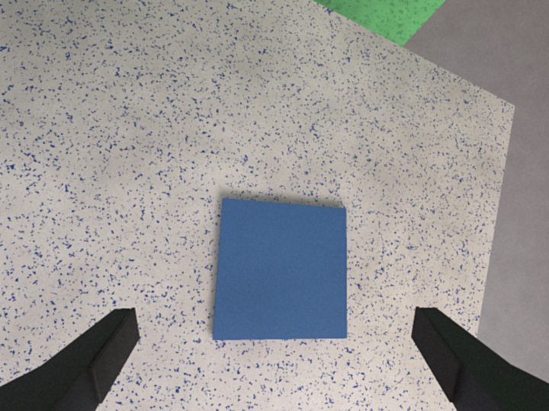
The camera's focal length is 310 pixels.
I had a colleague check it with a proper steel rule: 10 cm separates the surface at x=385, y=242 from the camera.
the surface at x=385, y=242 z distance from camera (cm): 10
